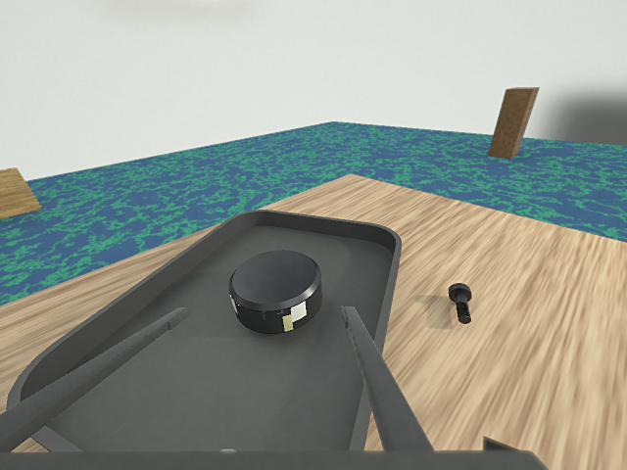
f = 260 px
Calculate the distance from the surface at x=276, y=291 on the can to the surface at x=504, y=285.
They're about 22.9 centimeters apart.

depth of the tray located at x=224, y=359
20.8 centimeters.

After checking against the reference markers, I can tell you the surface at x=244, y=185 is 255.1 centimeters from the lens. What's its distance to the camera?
Using the given value, 255.1 centimeters.

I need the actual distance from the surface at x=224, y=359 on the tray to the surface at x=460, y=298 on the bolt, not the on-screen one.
Straight line: 20.8 centimeters.

